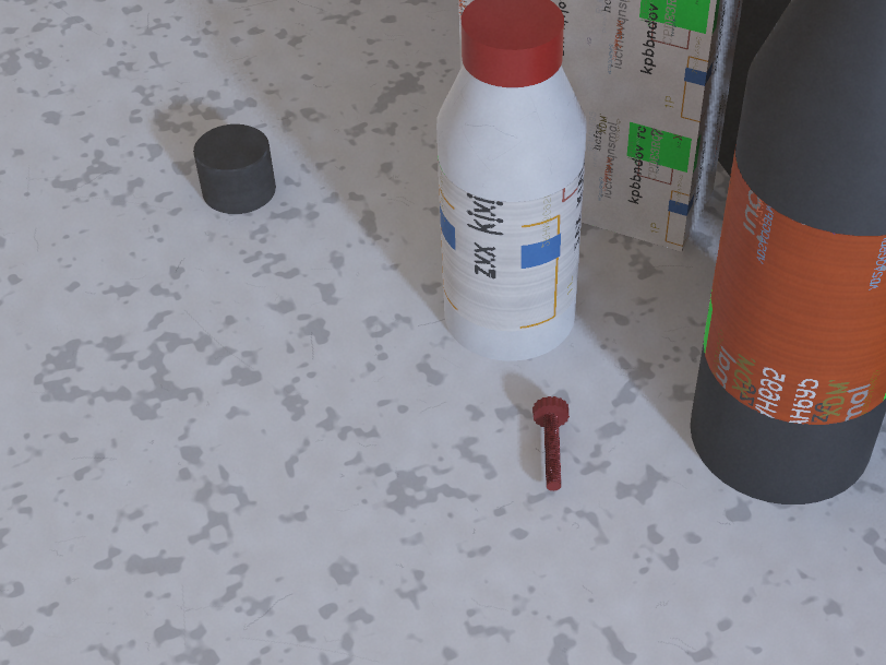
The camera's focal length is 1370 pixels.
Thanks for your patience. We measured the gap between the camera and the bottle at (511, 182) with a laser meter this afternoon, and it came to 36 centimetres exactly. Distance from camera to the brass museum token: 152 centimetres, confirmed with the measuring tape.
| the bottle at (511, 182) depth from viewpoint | 36 centimetres |
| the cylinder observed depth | 44 centimetres |
